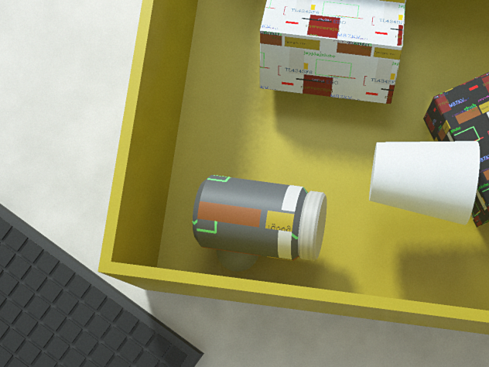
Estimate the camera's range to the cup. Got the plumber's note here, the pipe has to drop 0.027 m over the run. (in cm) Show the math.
Actual size ≈ 8.5 cm
Opposite edges: (372, 169), (477, 184)
Apparent size = √((477 - 372)² + (184 - 169)²) = 106 px
Focal length ≈ 790 px
Depth = focal length · actual size / apparent size = 790 · 8.5 / 106 = 63.3 cm
